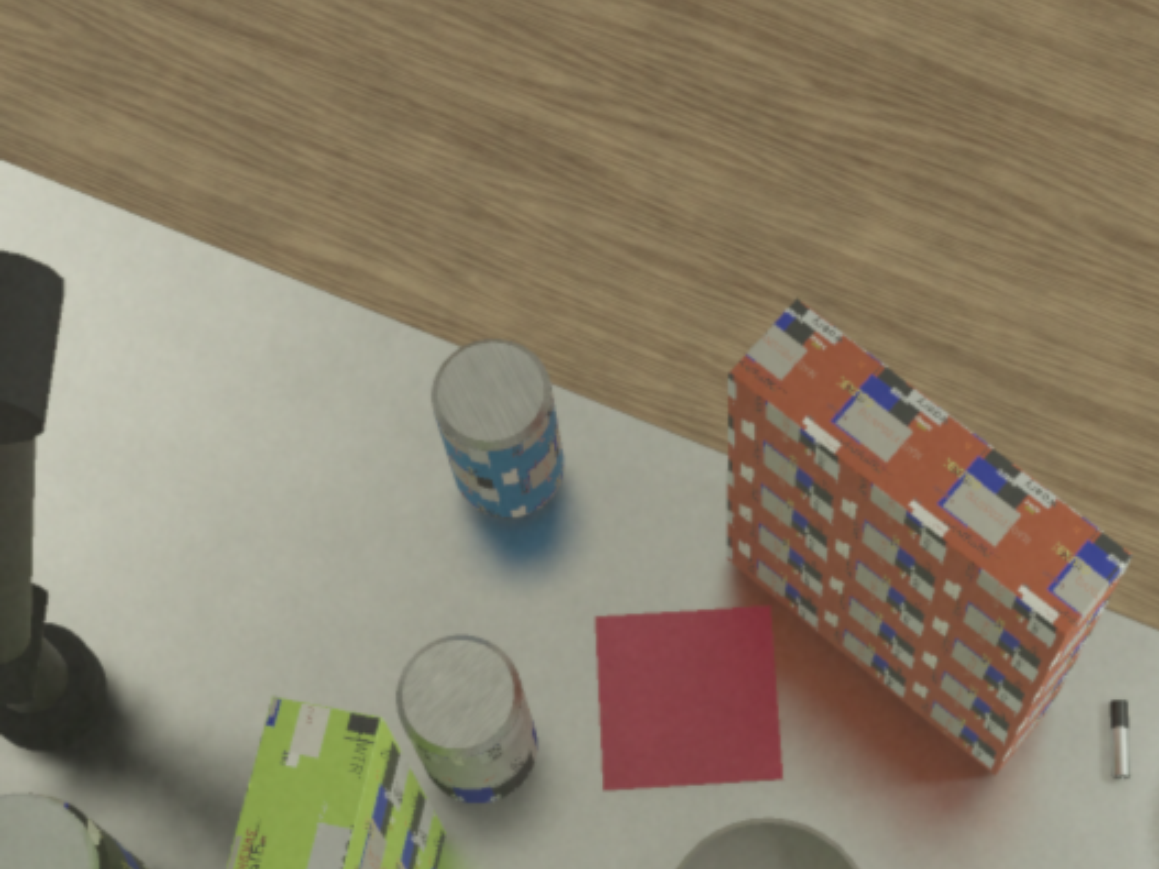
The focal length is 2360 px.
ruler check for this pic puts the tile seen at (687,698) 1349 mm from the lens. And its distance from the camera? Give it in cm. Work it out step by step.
Distance = 134.9 cm (your figure)
There's nothing to calculate: the depth is 134.9 cm.
